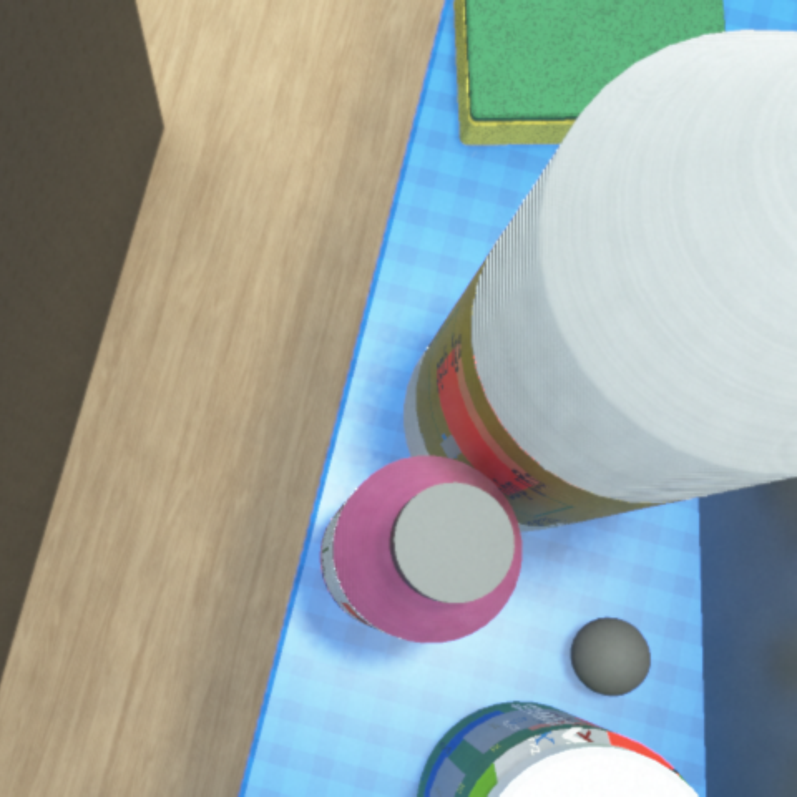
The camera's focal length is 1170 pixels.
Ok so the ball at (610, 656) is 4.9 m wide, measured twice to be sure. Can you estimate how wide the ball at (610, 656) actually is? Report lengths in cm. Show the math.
4.9 m can't be right, so I'll go by the picture.
Distance ≈ 41.7 cm
Opposite edges: (582, 628), (639, 685)
Size in pixels = √((639 - 582)² + (685 - 628)²) = 81 px
True size = distance · size in pixels / focal length = 41.7 · 81 / 1170 = 2.9 cm
